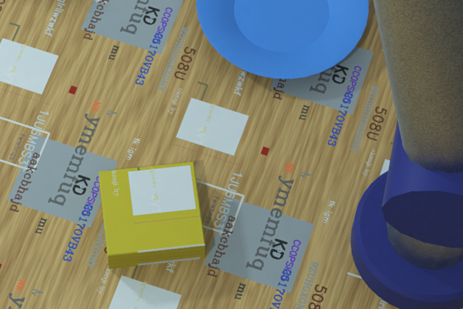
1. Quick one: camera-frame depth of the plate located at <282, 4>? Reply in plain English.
I'd estimate 1.44 m.
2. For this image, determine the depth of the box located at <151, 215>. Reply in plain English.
About 1.33 m from the camera.
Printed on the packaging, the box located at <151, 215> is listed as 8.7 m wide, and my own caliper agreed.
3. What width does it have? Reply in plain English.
It looks closer to 0.07 m, so I'd double-check that 8.7 m.
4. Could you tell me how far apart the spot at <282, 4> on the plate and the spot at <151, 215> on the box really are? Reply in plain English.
Roughly 0.23 m in a straight line.
